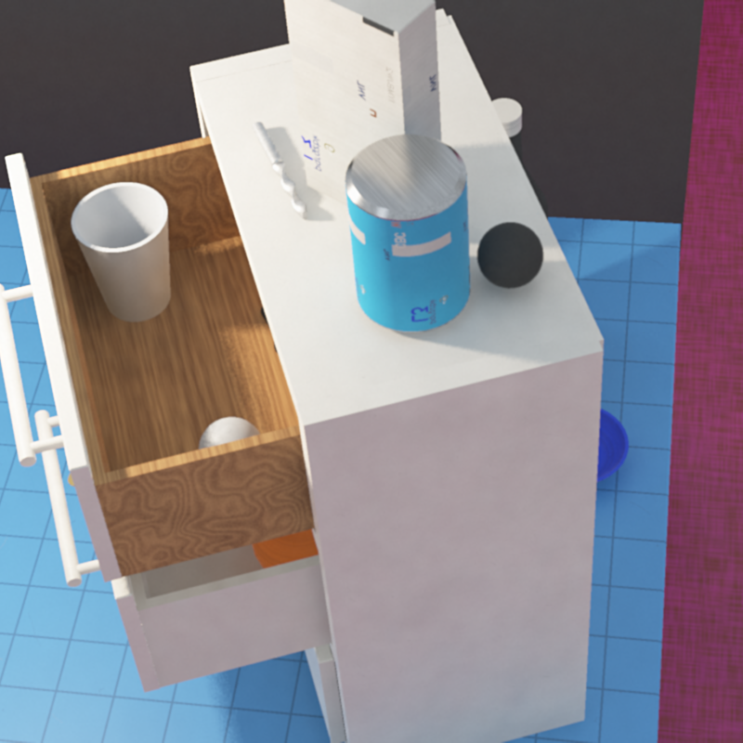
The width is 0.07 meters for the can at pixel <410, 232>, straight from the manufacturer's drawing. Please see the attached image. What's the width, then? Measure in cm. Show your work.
True size ≈ 7.0 cm (as stated)
There's nothing to calculate: the width is 7.0 cm.
